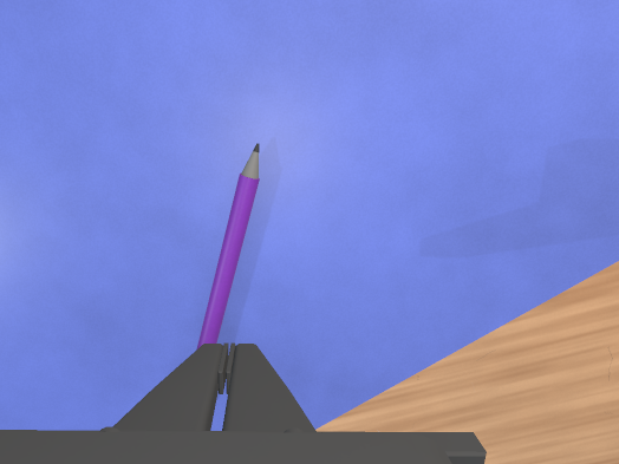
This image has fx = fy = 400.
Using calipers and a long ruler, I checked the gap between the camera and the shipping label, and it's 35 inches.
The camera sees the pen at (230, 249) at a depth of 6 inches.
